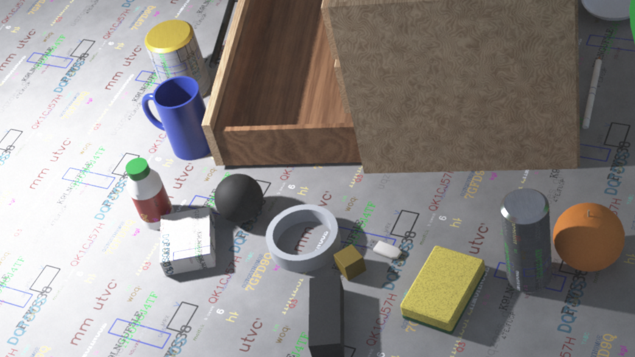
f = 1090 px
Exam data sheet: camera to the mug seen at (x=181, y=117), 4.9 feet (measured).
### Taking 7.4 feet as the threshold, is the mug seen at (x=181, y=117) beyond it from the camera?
No

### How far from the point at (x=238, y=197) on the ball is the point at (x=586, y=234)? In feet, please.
~1.4 feet

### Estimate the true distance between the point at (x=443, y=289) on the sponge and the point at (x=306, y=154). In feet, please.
~1 foot

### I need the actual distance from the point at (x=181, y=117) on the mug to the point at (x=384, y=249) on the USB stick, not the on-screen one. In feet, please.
~1.1 feet

